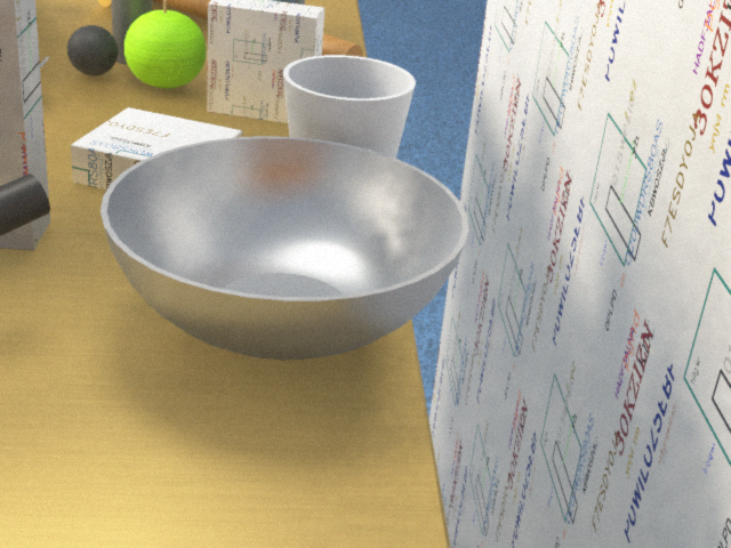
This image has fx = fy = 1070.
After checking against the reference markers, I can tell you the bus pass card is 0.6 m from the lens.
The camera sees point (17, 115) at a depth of 0.571 m.
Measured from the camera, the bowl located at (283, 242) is 0.619 m away.
